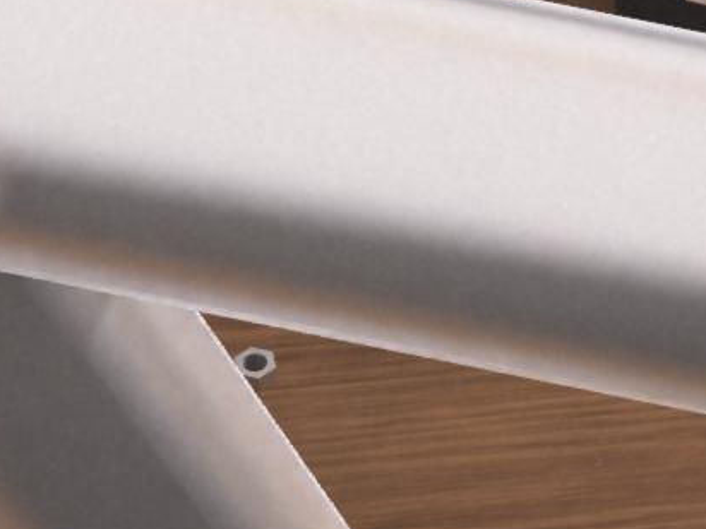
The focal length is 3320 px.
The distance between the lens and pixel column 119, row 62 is 22.4 inches.
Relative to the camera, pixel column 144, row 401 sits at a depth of 24.9 inches.
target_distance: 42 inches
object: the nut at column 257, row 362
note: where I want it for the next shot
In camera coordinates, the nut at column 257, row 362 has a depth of 43 inches.
